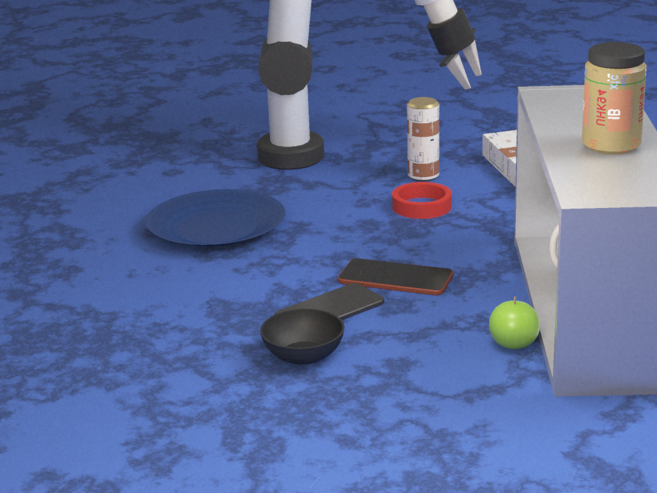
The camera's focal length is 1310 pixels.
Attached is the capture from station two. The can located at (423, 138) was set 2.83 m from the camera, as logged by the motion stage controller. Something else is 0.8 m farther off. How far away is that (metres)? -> 3.63 m
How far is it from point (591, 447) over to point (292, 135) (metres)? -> 1.28 m
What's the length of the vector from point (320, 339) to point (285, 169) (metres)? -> 0.83 m
